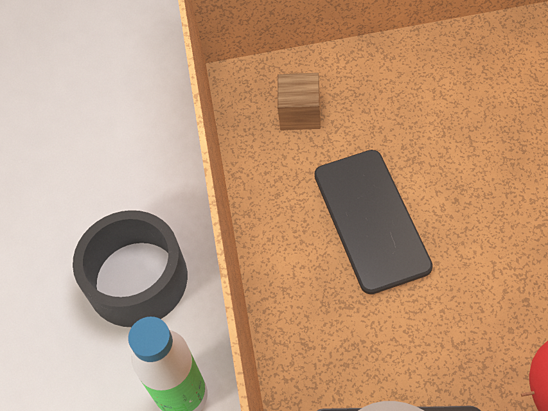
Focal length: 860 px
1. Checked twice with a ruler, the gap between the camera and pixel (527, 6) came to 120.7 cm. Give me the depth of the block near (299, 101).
Approx. 109.1 cm.
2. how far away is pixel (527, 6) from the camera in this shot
120.7 cm.
